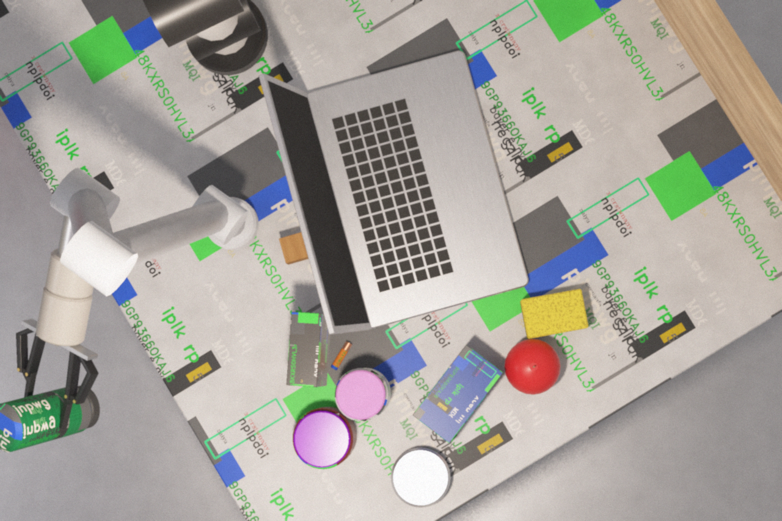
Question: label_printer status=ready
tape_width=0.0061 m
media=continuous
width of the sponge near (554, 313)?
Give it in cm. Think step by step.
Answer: Depth: about 230.4 cm
Endpoints: (550, 294), (557, 333)
Apparent span = sqrt((557 - 550)^2 + (333 - 294)^2) = 40 px
Focal length: about 1620 px
Real span = depth * apparent span / focal length = 230.4 * 40 / 1620 = 5.7 cm
